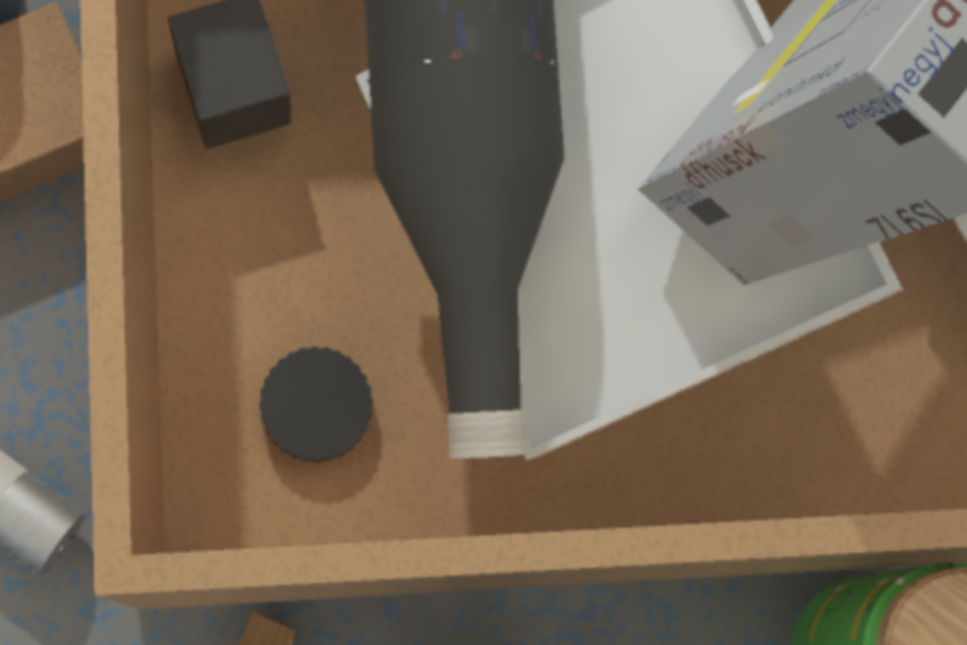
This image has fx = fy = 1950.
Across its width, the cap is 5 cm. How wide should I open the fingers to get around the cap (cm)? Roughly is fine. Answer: 5 cm
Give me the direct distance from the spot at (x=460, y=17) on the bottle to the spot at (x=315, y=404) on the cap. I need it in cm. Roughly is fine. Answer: I get 21 cm.
